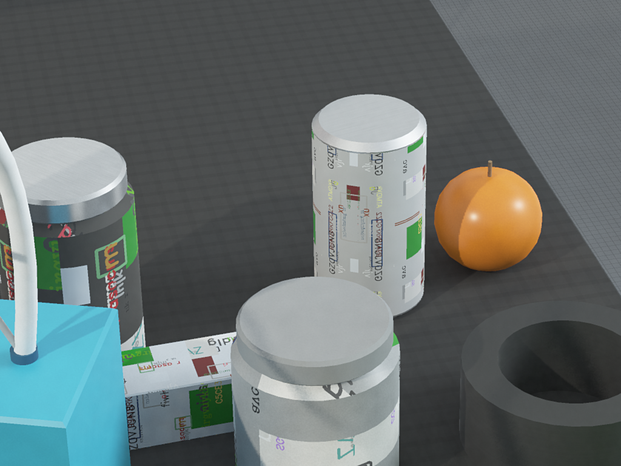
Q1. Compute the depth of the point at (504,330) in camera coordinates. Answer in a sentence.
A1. It's about 106.7 cm away.

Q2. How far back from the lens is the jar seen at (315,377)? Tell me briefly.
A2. Close to 96.1 cm.

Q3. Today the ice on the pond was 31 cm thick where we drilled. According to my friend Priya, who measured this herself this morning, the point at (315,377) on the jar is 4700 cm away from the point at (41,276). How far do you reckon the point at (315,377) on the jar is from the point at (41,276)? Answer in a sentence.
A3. That 4700 cm doesn't fit this picture. I'd estimate 17.9 cm.

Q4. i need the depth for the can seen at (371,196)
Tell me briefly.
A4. Somewhere near 111.1 cm.

